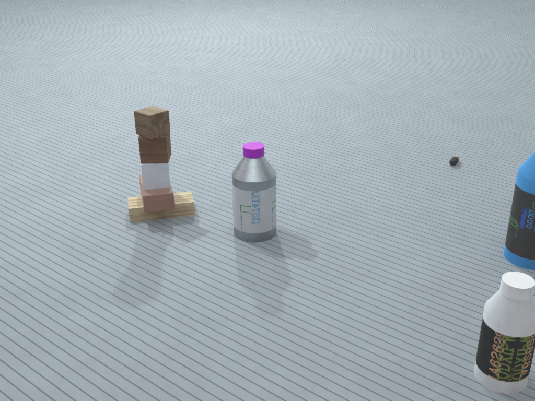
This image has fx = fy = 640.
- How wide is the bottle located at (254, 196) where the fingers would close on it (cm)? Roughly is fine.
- about 6 cm
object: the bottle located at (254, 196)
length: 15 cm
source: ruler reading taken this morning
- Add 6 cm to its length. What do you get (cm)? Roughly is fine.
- 21 cm
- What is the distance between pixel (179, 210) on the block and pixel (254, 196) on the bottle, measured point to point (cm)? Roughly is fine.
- about 16 cm
